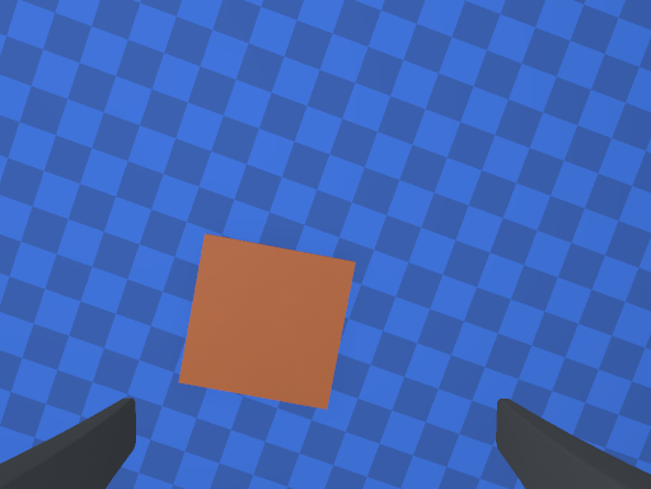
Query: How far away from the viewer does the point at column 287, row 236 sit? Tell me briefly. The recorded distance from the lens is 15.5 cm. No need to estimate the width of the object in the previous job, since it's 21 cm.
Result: No need to estimate: it's 15.5 cm.
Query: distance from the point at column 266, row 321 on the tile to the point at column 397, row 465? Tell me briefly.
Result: I get 6.6 cm.
